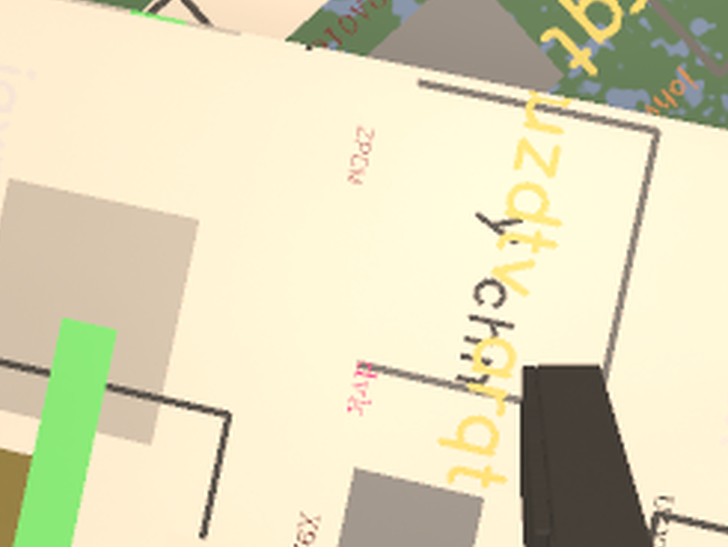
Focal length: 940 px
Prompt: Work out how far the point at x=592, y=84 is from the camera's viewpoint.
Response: 17.5 centimeters

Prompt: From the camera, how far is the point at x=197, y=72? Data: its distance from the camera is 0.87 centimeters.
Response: About 17.8 centimeters, going by the photo. Is 0.87 centimeters a typo?

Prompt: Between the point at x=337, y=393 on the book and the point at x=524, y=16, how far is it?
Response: 7.9 centimeters

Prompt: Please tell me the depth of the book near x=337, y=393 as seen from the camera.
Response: 17.3 centimeters

